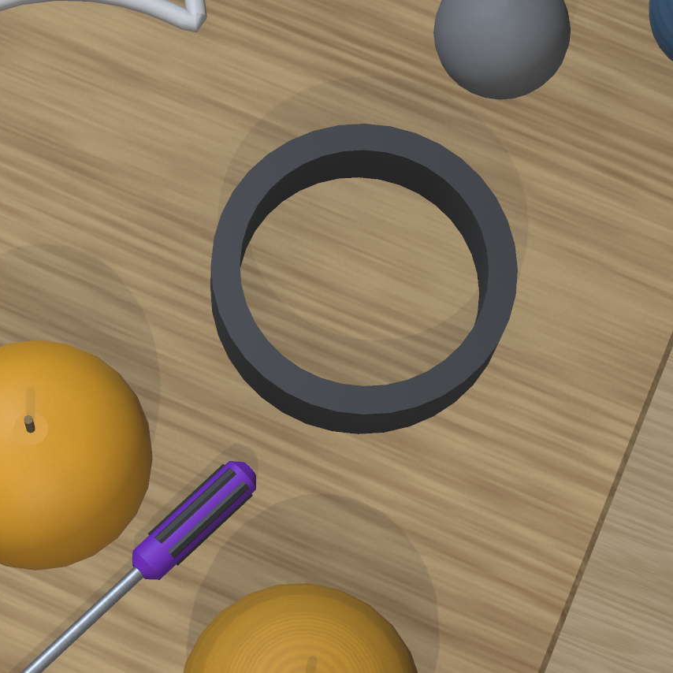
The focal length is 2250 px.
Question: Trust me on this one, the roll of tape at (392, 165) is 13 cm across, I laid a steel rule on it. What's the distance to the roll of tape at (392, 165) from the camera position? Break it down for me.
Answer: Actual span ≈ 13.0 cm, as given
Edges: (221, 213), (498, 342)
Span in the image = √((498 - 221)² + (342 - 213)²) = 306 px
Depth = focal length · actual span / span in the image = 2250 · 13.0 / 306 = 95.6 cm
